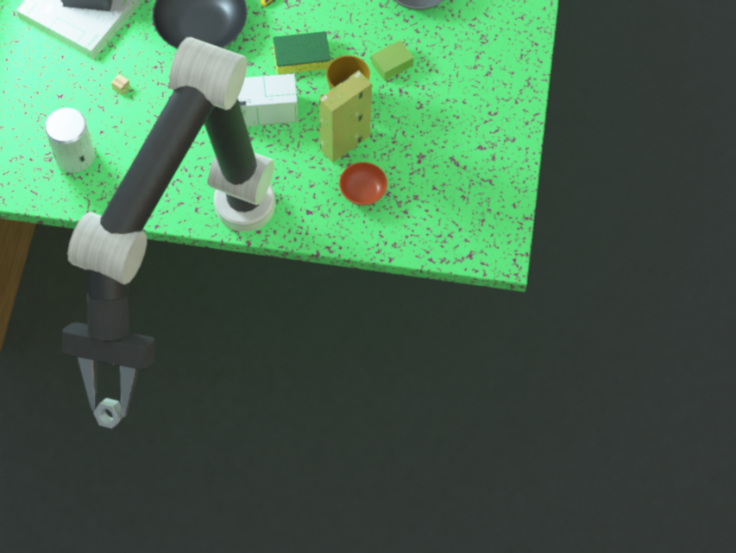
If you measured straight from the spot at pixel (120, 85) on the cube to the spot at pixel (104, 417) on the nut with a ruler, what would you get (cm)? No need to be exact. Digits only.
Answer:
72
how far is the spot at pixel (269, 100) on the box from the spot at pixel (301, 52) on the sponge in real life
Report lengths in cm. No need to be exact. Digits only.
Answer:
15
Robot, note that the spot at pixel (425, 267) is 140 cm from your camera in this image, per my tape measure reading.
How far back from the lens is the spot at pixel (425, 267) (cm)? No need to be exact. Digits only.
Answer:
140
